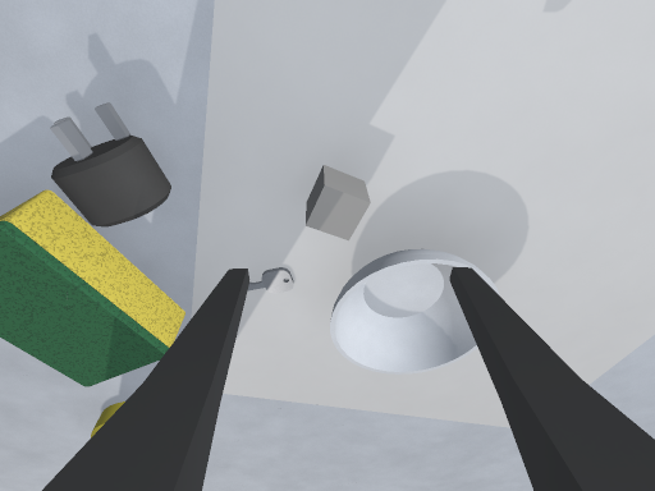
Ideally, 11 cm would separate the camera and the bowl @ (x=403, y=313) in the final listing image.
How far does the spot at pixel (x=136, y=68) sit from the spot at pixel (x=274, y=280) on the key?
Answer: roughly 13.8 cm
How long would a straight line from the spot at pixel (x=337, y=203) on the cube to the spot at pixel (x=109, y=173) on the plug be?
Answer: roughly 10.3 cm
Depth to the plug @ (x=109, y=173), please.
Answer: roughly 14.7 cm
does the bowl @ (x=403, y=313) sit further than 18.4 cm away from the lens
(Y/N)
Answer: Y
